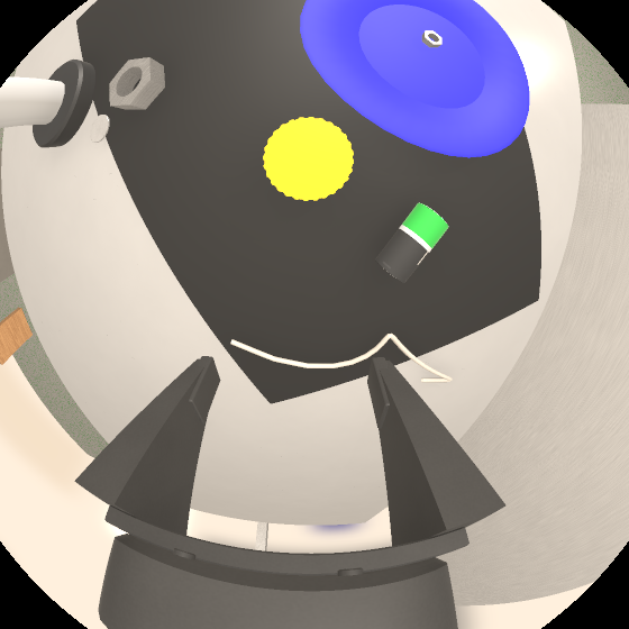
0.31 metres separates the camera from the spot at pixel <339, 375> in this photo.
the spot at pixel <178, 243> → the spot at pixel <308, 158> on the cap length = 0.16 metres.
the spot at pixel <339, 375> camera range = 0.31 metres.
